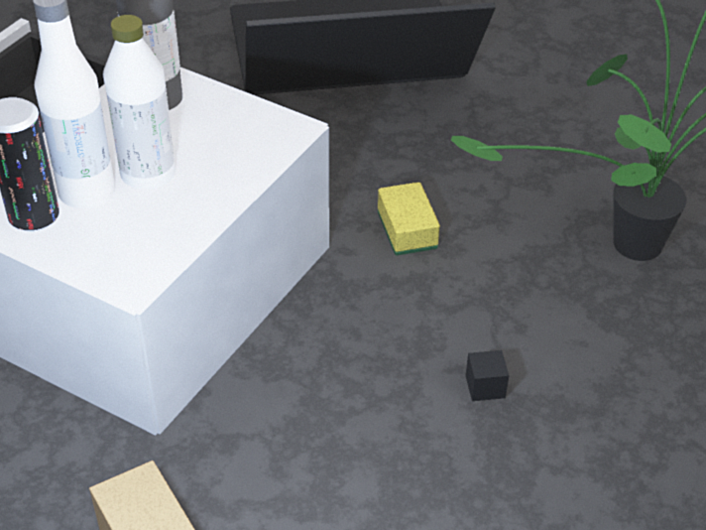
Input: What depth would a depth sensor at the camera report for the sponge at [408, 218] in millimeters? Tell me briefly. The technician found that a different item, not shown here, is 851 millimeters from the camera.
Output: The sponge at [408, 218] sits 1517 millimeters from the camera.
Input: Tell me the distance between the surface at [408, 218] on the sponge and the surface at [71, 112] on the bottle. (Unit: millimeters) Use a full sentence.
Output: Going straight from the surface at [408, 218] on the sponge to the surface at [71, 112] on the bottle covers 464 millimeters.
